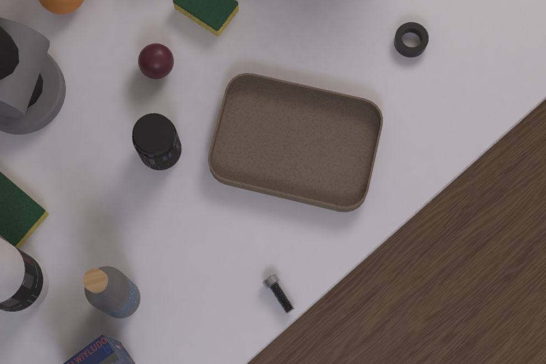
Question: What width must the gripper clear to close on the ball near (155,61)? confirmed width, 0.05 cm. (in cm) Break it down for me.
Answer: 0.05 cm can't be right, so I'll go by the picture.
Depth ~ 157.8 cm
Edge pixels: (143, 48), (168, 73)
Apparent size = sqrt((168 - 143)**2 + (73 - 48)**2) = 35 px
Focal length ~ 1010 px
Real size = depth * apparent size / focal length = 157.8 * 35 / 1010 = 5.5 cm
